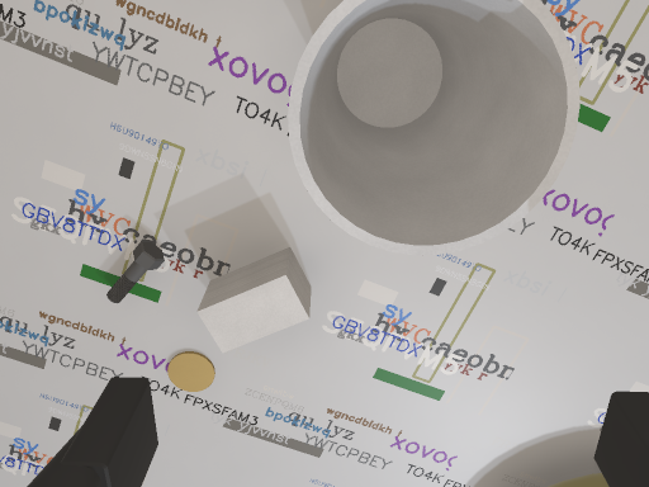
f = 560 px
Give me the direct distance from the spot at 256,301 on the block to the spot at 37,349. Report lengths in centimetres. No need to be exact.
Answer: 14
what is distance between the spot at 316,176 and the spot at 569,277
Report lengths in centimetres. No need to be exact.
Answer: 18
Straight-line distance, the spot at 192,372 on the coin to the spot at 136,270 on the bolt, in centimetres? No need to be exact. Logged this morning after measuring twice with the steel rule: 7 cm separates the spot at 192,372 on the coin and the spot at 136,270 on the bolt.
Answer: 7
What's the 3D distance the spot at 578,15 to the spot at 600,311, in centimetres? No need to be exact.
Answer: 15
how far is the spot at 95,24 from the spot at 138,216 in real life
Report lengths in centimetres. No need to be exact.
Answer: 9
